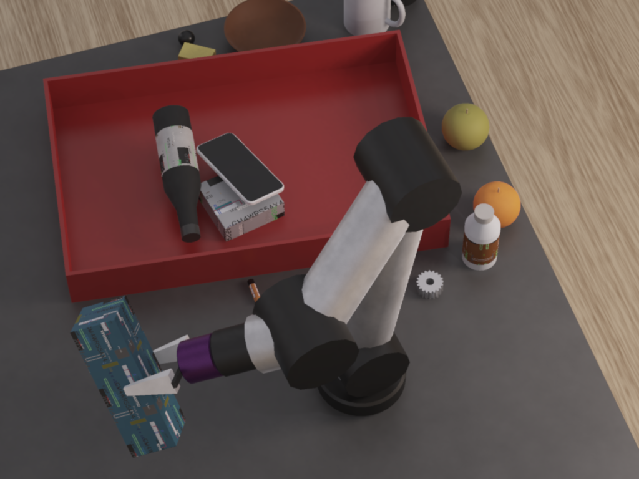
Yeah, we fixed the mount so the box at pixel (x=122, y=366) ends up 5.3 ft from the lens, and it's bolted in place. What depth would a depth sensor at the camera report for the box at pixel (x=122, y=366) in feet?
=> From what you told me, 5.3 ft.
